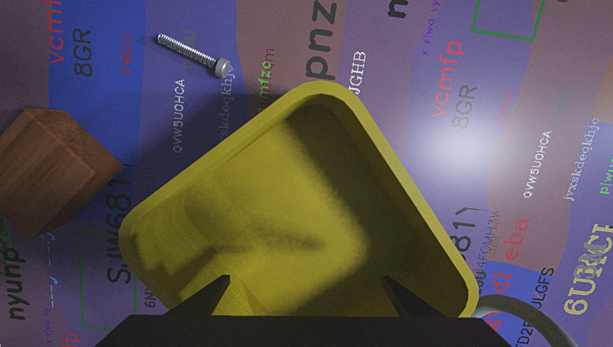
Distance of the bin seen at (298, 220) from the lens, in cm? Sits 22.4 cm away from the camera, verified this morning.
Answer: It's 22.4 cm.
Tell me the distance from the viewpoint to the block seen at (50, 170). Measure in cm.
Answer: 18.3 cm from the camera.
